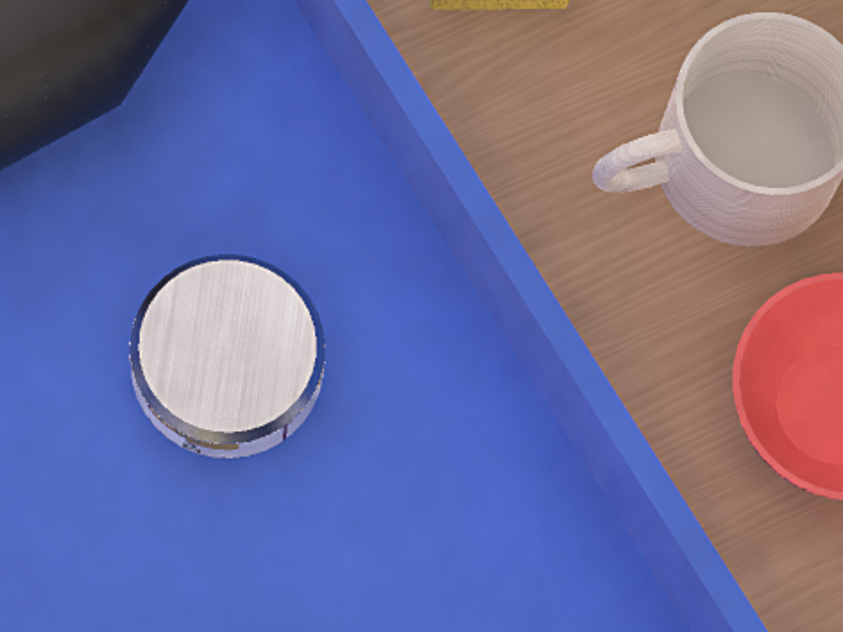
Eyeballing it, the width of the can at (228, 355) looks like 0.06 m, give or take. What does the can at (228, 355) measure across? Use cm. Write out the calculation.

Distance ≈ 157.4 cm
Endpoints: (131, 356), (324, 356)
Size in pixels = 324 - 131 = 193 px
Focal length ≈ 3630 px
Real size = distance × size in pixels / focal length = 157.4 × 193 / 3630 = 8.4 cm
